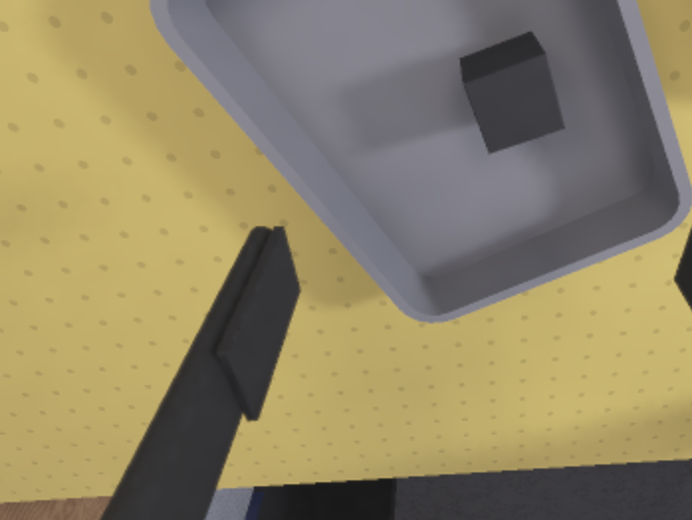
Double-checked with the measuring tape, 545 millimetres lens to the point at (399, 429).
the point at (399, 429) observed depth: 545 millimetres
